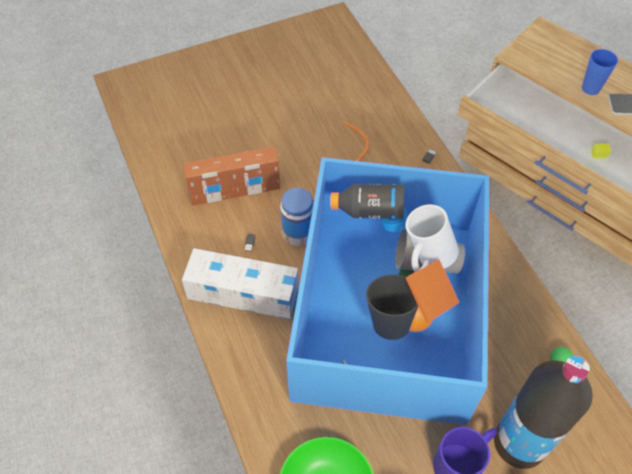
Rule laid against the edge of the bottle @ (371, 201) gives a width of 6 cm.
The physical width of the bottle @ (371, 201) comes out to 6 cm.
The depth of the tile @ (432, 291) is 118 cm.
